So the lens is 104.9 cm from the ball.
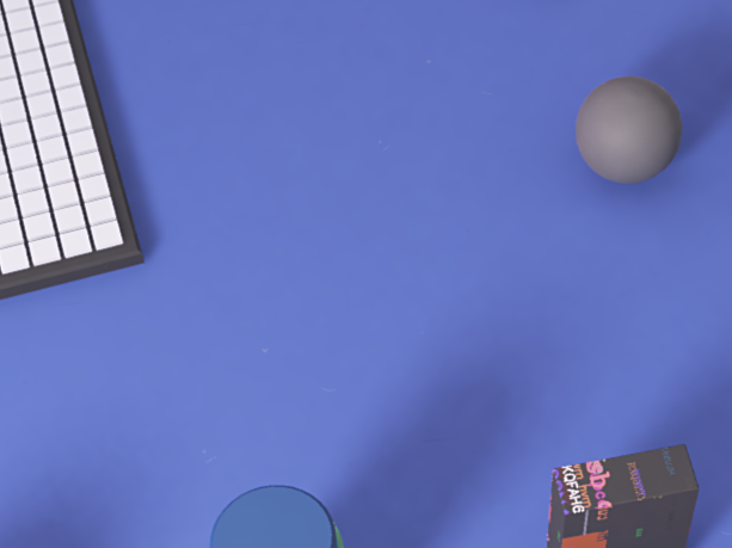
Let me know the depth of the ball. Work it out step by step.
Distance from the camera ≈ 104.9 cm (as stated)
Answer: 104.9 cm
